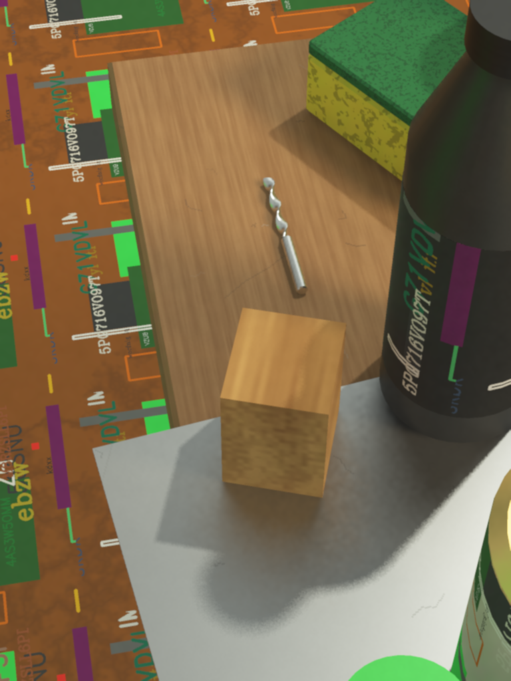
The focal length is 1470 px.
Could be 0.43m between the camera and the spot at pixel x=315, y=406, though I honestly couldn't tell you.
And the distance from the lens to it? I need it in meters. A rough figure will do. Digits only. 0.45
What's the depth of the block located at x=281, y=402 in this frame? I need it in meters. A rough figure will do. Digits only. 0.46
